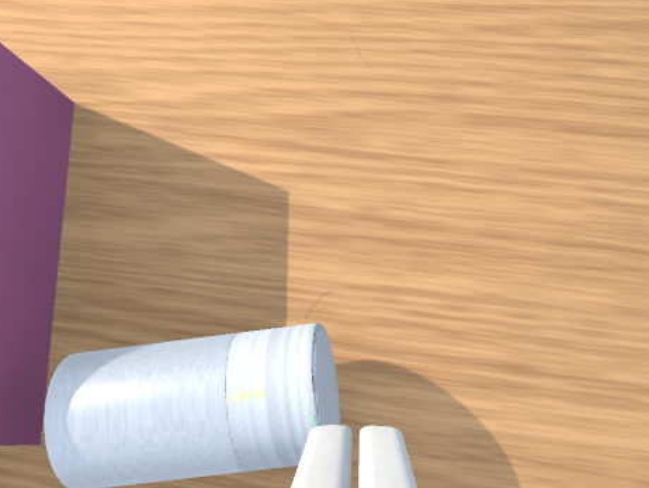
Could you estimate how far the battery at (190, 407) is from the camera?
About 14.4 cm

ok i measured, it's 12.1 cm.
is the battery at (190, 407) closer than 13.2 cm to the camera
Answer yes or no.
Yes

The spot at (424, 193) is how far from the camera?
About 14.4 cm

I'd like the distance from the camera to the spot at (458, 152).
About 14.5 cm

